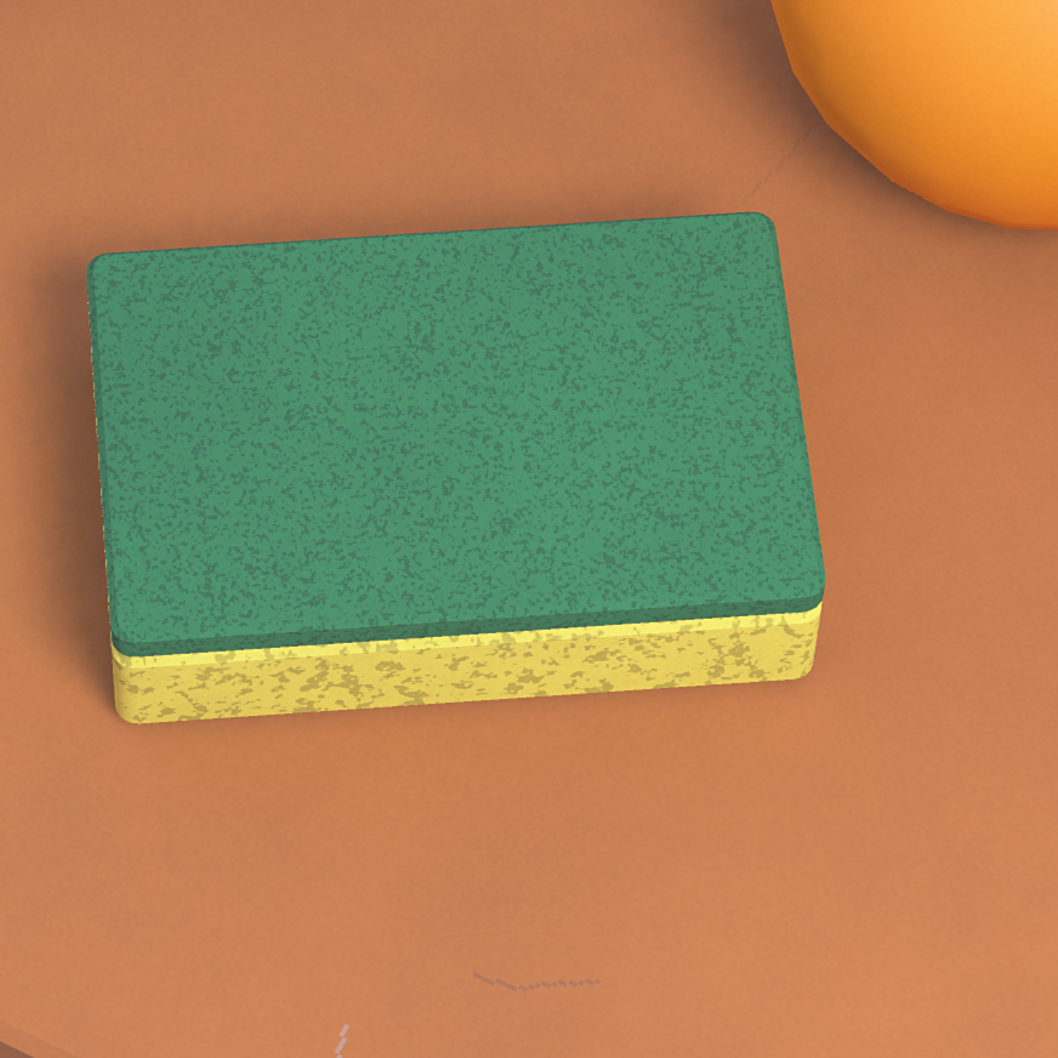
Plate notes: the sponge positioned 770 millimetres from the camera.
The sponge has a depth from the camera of 770 millimetres.
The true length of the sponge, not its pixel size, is 96 millimetres.
